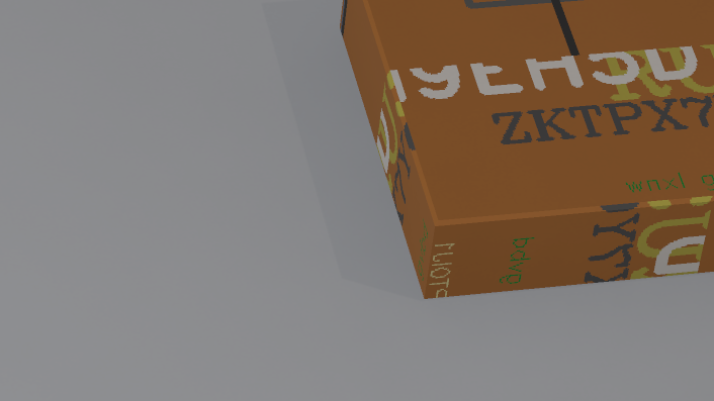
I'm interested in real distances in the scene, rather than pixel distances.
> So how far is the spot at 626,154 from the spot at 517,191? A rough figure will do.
roughly 1 inch
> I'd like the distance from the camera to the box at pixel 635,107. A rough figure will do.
Looks like 33 inches.
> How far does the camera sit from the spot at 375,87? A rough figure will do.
Somewhere near 33 inches.
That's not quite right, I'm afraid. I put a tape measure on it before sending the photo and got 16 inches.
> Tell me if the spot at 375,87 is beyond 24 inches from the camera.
No
